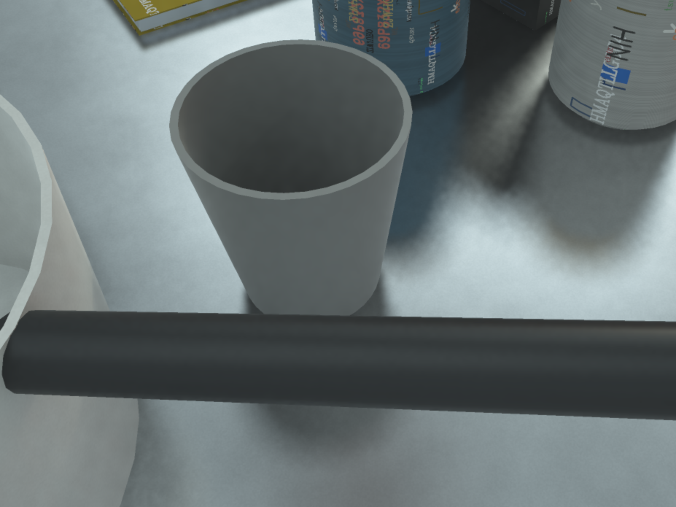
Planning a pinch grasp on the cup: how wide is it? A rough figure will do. 0.08 m
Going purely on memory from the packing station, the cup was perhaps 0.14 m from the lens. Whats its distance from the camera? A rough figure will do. 0.35 m
